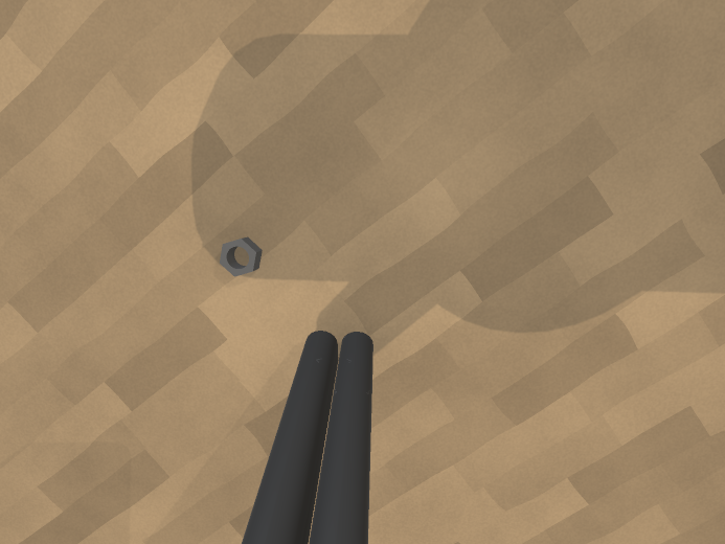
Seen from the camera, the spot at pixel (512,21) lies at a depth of 8.4 centimetres.
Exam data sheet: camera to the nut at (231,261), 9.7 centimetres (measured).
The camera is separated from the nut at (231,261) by 9.7 centimetres.
